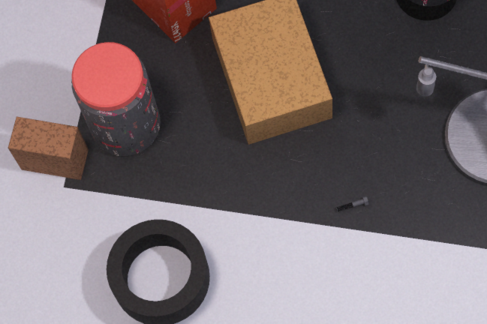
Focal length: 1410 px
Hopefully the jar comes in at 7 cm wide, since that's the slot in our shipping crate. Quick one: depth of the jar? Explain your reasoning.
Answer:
Physical size ≈ 8.0 cm
Endpoints: (81, 113), (149, 84)
Apparent size = sqrt((149 - 81)^2 + (113 - 84)^2) = 74 px
Depth = focal length * physical size / apparent size = 1410 * 8.0 / 74 = 152.4 cm
